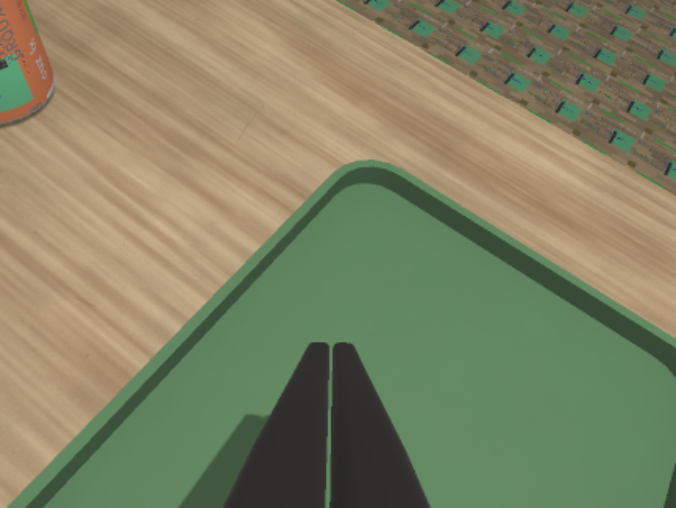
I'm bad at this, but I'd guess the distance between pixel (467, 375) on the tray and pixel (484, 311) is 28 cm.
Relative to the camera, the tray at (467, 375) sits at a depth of 22 cm.
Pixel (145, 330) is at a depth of 22 cm.
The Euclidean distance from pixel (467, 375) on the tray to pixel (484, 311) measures 3 cm.
